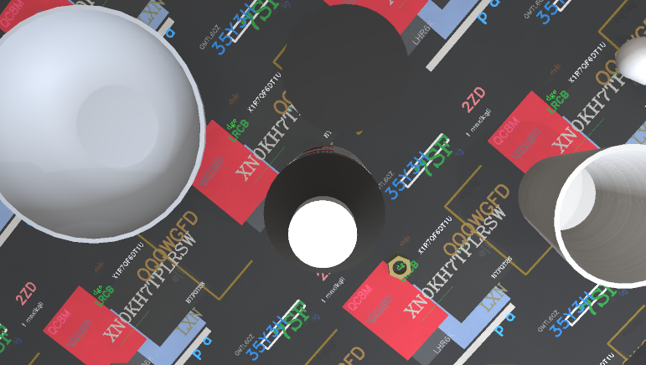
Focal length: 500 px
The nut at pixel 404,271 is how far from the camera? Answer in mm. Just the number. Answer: 379
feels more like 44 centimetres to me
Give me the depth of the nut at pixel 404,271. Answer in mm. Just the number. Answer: 379
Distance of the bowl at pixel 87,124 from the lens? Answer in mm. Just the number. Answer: 372
